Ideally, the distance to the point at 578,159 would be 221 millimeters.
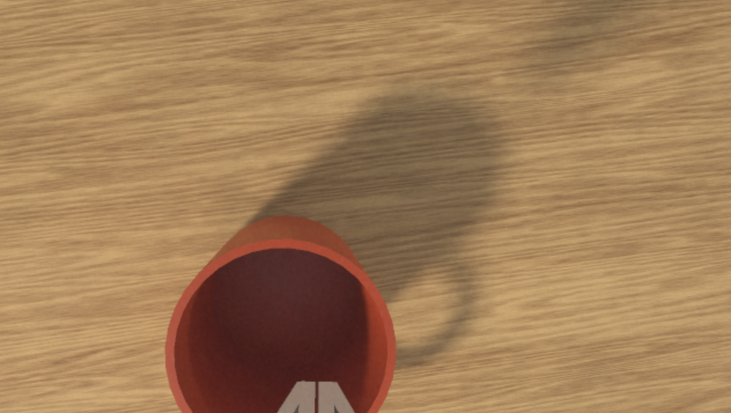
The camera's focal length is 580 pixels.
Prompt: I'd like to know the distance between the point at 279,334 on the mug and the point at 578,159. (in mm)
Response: 174

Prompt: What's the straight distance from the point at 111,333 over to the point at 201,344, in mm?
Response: 69

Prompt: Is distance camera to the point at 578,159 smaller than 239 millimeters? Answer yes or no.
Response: No.

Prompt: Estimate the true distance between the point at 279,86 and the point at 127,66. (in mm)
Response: 73

